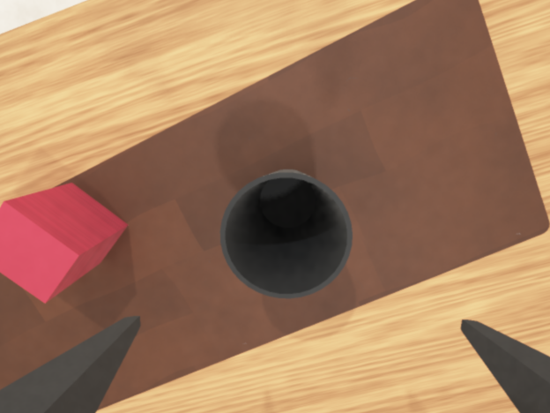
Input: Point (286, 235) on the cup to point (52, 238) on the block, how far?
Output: 6.6 inches
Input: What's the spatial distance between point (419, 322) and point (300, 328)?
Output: 4.4 inches
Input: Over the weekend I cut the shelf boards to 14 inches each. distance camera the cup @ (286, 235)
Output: 11.3 inches
